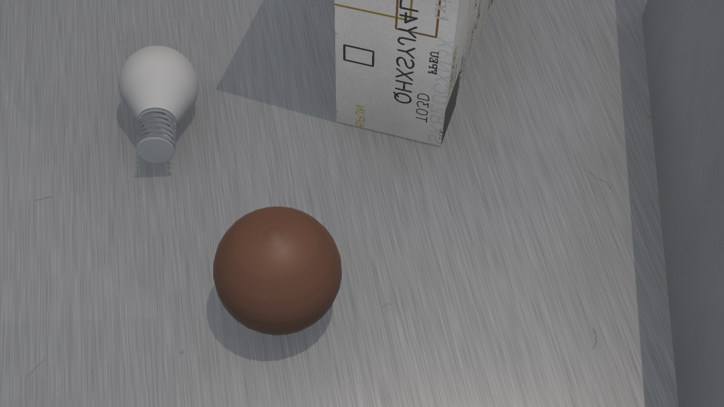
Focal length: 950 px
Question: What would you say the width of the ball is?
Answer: Just about 3.3 centimetres.

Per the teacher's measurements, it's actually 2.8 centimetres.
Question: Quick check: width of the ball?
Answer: 2.8 centimetres wide.

